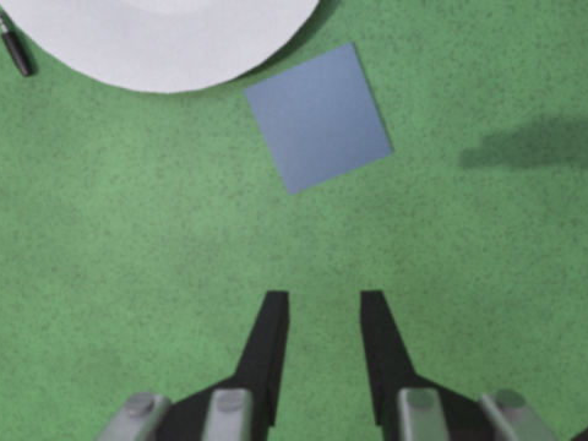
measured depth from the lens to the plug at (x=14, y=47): 10 inches
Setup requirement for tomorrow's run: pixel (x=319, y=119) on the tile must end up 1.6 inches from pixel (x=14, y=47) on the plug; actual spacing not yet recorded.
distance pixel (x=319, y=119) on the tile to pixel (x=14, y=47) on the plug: 7.2 inches
